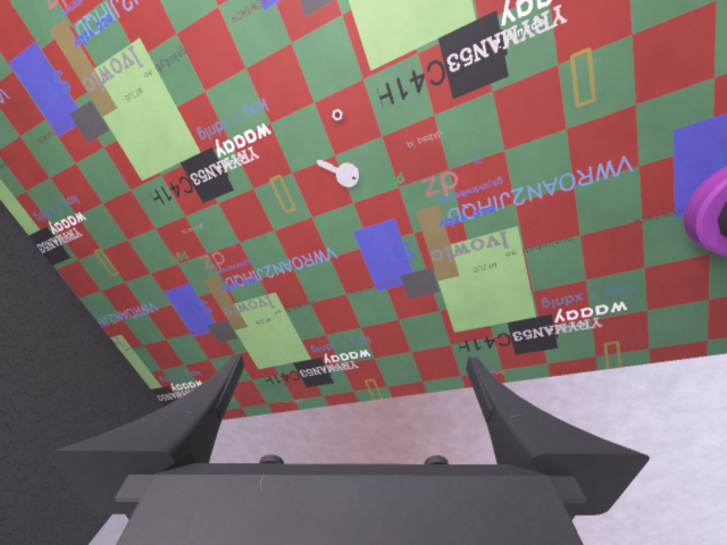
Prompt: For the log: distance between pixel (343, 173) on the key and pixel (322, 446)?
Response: 1835 mm

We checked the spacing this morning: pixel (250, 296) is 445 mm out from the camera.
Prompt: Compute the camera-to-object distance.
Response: 445 mm

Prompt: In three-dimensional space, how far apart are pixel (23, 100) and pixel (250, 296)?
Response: 347 mm

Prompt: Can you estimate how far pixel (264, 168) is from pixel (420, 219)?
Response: 184 mm

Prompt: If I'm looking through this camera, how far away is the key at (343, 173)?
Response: 344 mm

